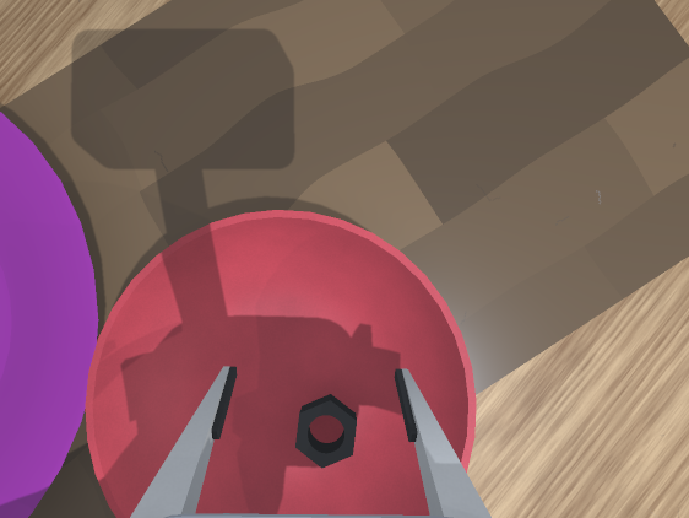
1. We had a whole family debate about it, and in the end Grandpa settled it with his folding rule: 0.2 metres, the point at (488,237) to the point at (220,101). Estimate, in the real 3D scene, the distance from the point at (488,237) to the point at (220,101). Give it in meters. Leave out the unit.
0.2
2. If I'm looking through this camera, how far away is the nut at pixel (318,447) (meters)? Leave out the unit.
0.251
